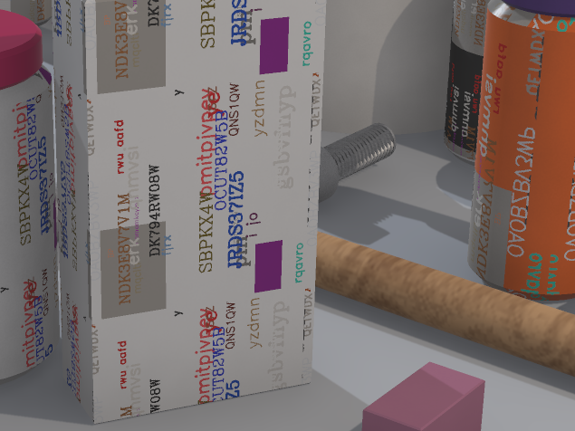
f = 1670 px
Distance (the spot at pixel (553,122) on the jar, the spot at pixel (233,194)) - 16.6 cm.
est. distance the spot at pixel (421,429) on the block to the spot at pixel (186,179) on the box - 12.8 cm.
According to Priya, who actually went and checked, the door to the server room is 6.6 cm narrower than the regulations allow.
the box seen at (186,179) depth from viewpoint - 62.9 cm.
